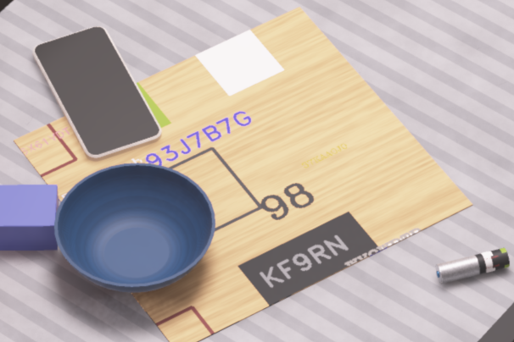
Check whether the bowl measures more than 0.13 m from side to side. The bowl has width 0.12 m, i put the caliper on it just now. no
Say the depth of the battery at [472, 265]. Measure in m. 2.66 m
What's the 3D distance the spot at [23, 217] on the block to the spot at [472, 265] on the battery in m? 0.34 m
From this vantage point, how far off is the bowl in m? 2.7 m
